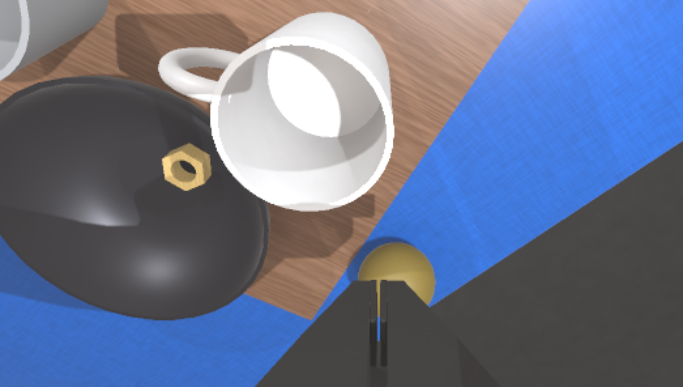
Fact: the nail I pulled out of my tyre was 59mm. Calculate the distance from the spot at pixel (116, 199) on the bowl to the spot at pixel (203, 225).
62mm

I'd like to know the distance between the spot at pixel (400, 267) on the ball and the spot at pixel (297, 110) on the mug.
123mm

